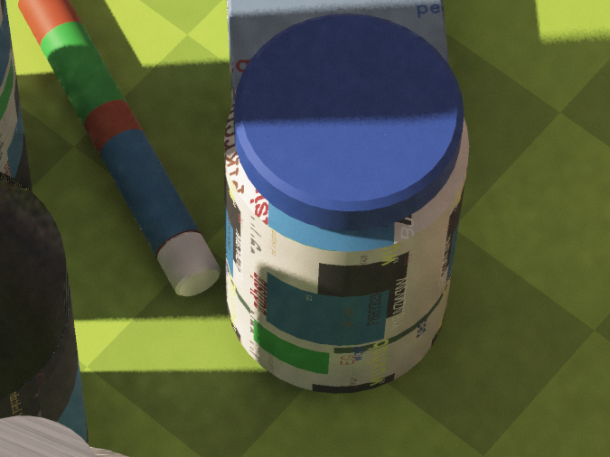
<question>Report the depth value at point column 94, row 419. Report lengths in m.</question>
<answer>~0.823 m.</answer>
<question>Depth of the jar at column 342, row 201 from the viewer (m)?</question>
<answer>~0.725 m.</answer>
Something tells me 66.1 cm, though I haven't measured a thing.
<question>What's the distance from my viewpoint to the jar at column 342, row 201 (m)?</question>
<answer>~0.725 m.</answer>
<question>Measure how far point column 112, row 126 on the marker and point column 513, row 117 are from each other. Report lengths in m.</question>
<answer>~0.13 m.</answer>
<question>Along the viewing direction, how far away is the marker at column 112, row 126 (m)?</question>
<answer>~0.854 m.</answer>
